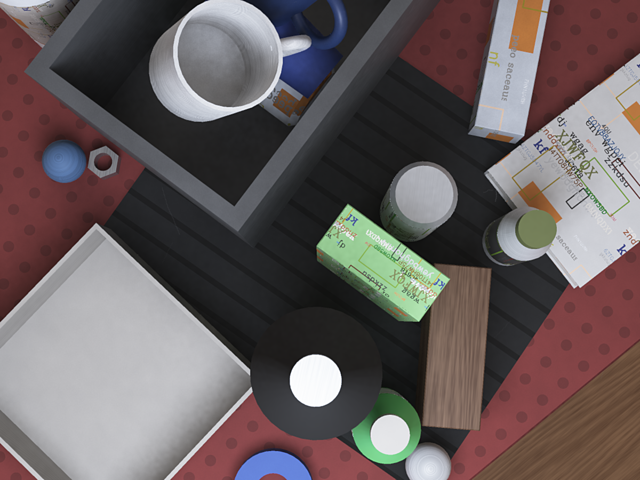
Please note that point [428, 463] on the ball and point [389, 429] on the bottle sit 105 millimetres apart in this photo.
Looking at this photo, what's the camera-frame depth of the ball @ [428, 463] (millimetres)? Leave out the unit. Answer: 834
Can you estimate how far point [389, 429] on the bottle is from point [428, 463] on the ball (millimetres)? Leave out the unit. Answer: 105
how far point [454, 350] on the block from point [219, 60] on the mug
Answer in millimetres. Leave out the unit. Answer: 304
